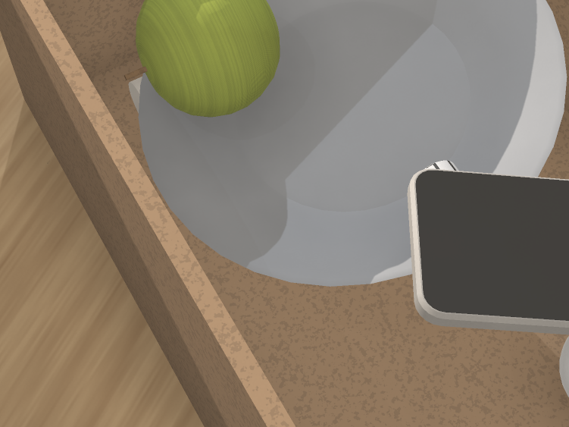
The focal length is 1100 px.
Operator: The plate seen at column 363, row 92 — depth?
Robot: Approx. 51.8 cm.
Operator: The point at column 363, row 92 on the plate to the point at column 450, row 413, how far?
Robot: Approx. 15.5 cm.
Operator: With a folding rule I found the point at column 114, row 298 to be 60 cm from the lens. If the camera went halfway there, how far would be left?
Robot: 30 cm.
